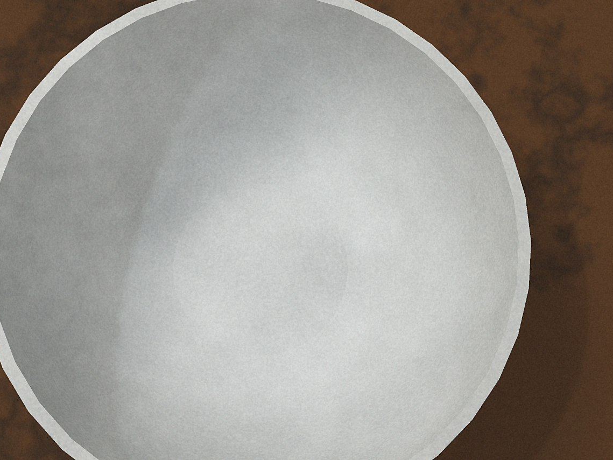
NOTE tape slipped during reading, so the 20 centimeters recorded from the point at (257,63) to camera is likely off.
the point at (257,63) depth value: 23 centimeters
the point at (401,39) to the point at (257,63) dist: 4 centimeters
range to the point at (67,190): 22 centimeters
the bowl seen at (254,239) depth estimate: 24 centimeters
